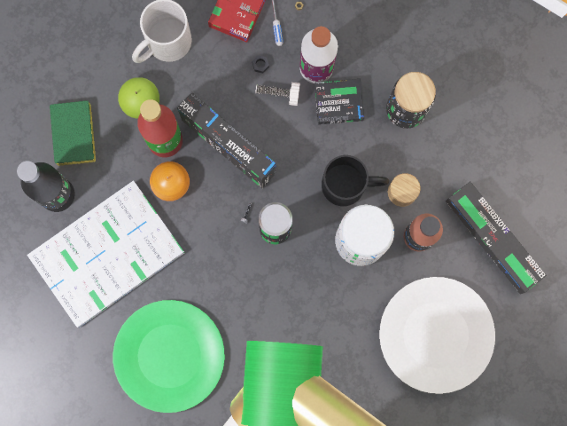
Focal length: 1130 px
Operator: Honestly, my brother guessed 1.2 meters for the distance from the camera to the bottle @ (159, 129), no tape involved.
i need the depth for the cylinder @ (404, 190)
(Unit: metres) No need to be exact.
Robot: 1.9
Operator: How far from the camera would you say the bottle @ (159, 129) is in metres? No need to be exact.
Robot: 1.7
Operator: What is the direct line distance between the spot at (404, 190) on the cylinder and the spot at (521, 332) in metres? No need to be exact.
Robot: 0.3
